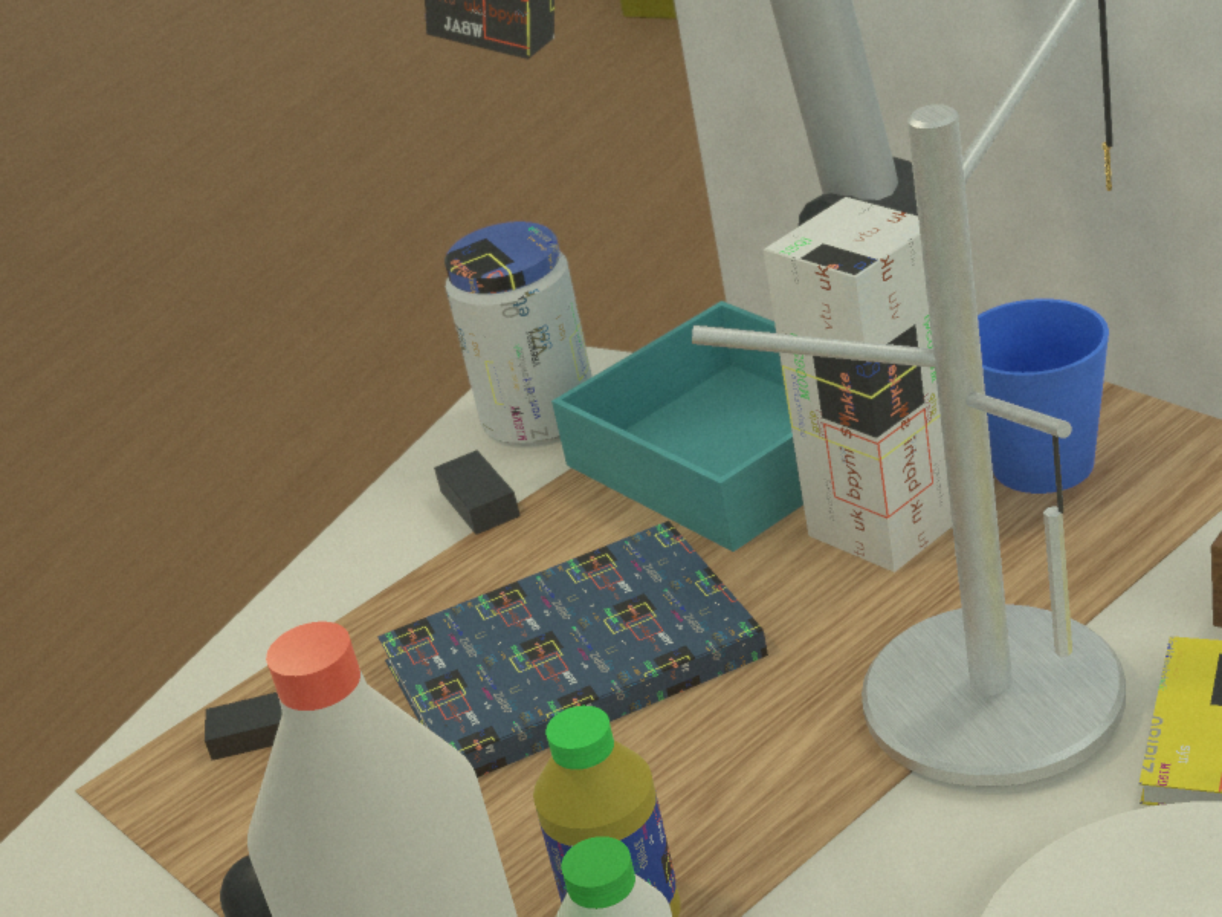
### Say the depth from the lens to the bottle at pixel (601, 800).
About 93.5cm

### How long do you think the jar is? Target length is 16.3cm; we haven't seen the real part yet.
About 15.2cm

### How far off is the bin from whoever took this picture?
About 136.7cm

